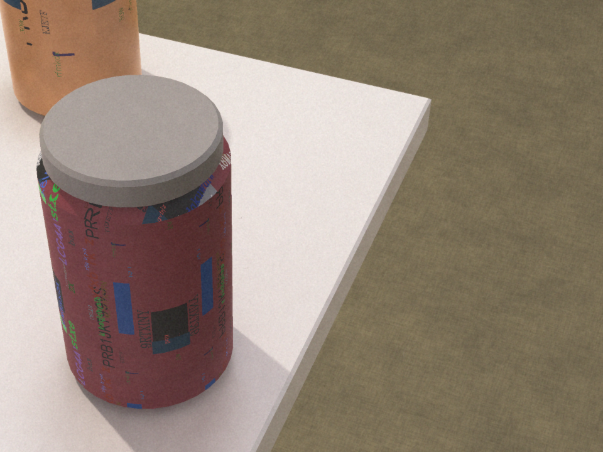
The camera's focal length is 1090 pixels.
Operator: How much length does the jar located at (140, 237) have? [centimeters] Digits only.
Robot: 16.5
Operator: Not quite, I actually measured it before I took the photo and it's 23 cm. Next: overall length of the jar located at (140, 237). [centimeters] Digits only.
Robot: 23
